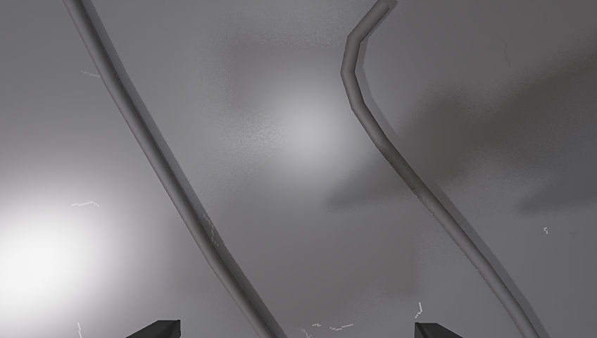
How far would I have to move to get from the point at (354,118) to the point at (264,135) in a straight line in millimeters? 38 mm
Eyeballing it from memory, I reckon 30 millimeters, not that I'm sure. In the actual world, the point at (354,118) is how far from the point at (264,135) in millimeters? 38 mm
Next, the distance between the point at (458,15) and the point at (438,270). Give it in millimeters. 106 mm
